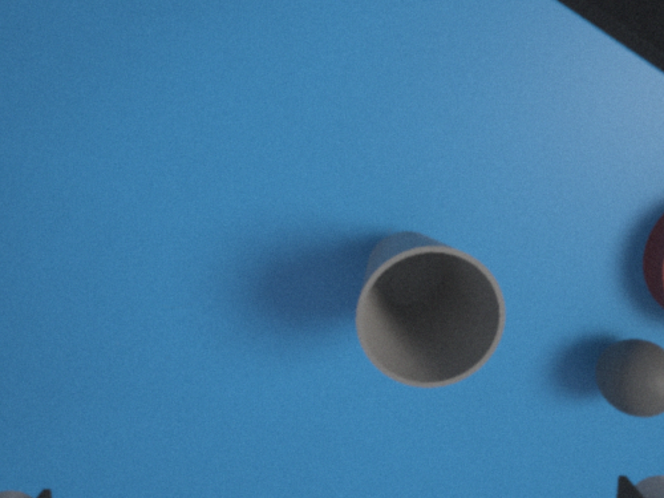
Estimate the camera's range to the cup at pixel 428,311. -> Roughly 0.36 m.
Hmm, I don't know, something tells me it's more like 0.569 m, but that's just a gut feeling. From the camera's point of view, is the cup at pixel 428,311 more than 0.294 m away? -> Yes
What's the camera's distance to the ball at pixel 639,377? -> Estimated at 0.343 m.
